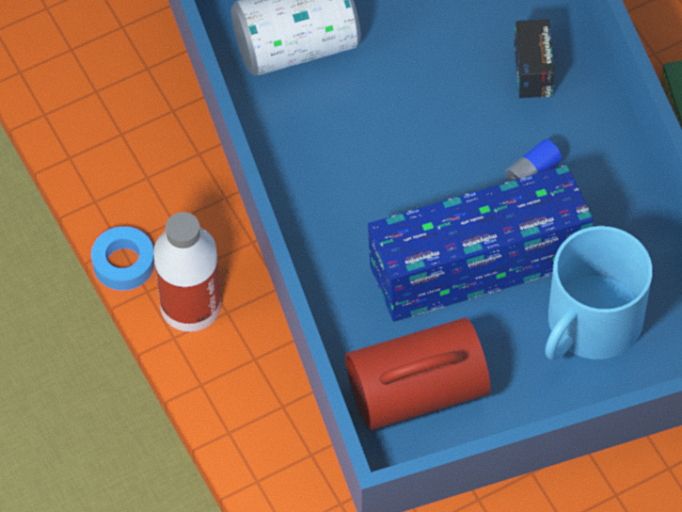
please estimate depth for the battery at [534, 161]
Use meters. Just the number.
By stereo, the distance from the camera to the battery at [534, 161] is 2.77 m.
2.77
